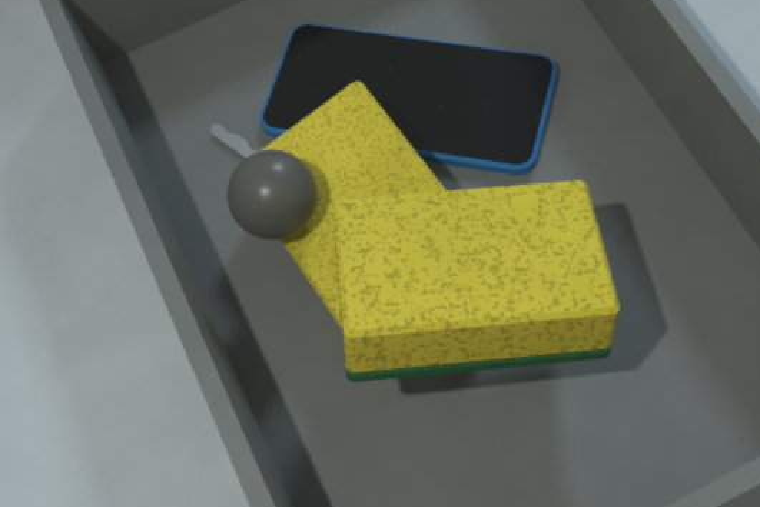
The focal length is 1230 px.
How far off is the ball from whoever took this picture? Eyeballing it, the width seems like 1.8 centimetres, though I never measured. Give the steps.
True size ≈ 3.8 cm
Edges: (228, 194), (317, 194)
Apparent size = 317 - 228 = 89 px
Distance from the camera = focal length × true size / apparent size = 1230 × 3.8 / 89 = 52.5 cm
